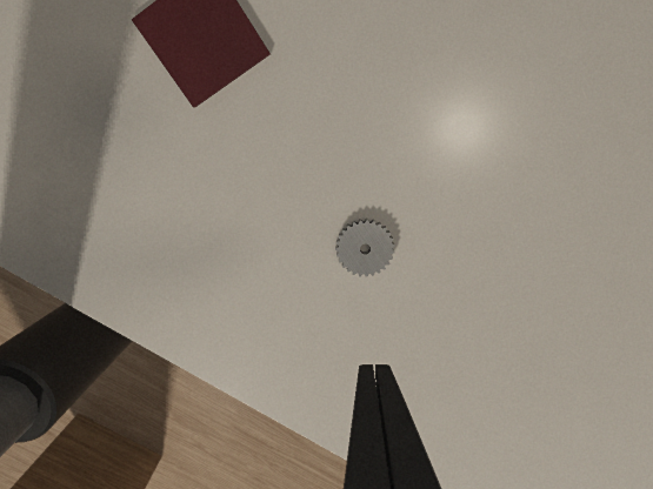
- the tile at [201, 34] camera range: 289 millimeters
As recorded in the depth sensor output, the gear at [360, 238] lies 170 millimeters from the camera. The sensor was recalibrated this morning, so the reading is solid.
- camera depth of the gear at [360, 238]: 170 millimeters
